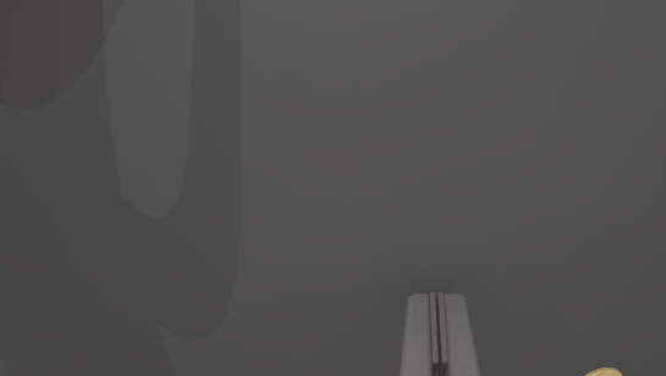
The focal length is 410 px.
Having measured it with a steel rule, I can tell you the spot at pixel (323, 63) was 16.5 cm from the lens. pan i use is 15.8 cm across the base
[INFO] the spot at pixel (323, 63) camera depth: 16.5 cm.
